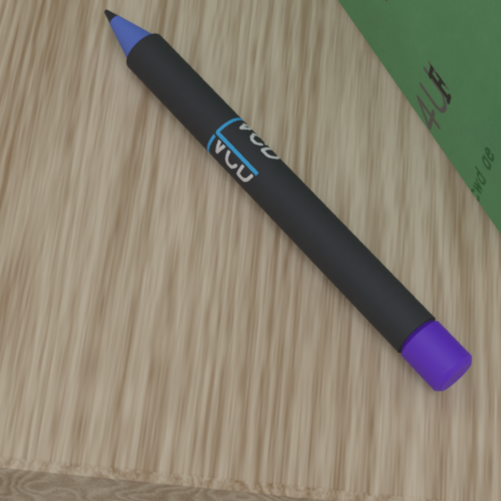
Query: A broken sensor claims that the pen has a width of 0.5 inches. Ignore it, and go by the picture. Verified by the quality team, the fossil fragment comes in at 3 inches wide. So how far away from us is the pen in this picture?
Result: 11 inches.
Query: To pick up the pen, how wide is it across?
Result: 0.4 inches.
